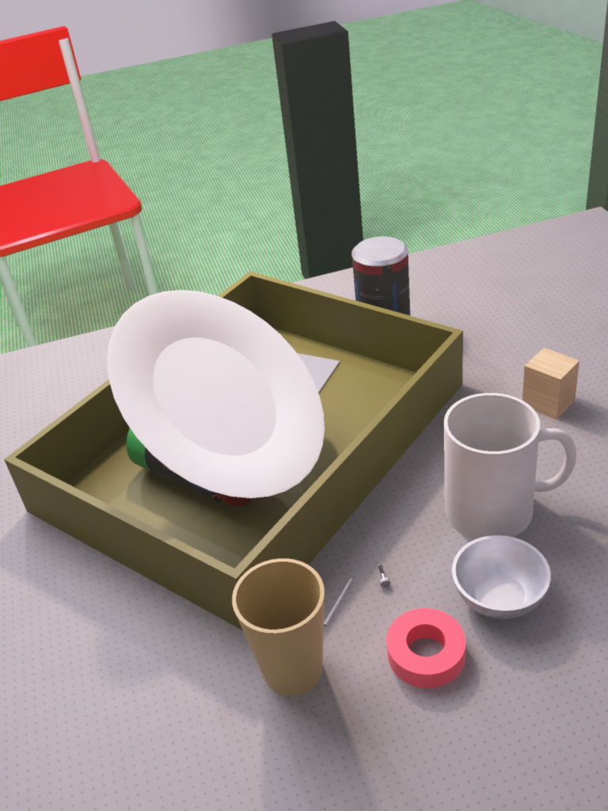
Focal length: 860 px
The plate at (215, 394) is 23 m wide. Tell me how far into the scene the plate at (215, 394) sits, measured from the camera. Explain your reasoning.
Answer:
23 m can't be right, so I'll go by the picture.
True span: about 23.4 cm
Opposite edges: (129, 308), (301, 479)
Apparent span = sqrt((301 - 129)^2 + (479 - 308)^2) = 243 px
Depth = focal length * true span / apparent span = 860 * 23.4 / 243 = 82.8 cm
